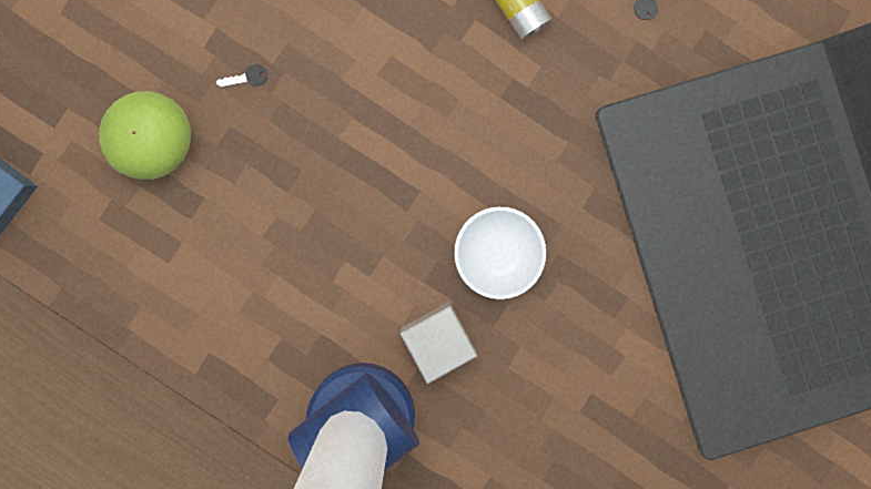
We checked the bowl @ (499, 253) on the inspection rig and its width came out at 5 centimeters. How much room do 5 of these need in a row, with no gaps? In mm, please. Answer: 250
